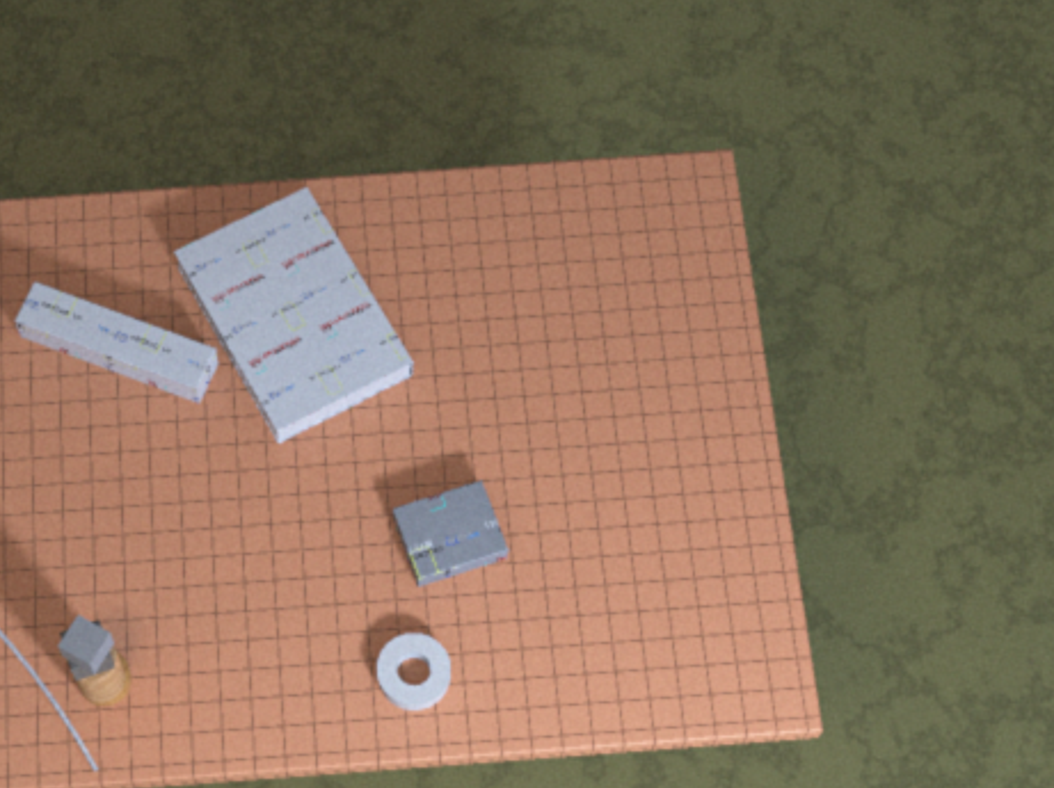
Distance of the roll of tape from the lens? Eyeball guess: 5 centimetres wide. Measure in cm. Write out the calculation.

True span ≈ 6.5 cm
Edge pixels: (378, 671), (449, 671)
Span in the image = 449 − 378 = 71 px
Focal length ≈ 2200 px
Depth = focal length × true span ÷ span in the image = 2200 × 6.5 ÷ 71 = 201.4 cm
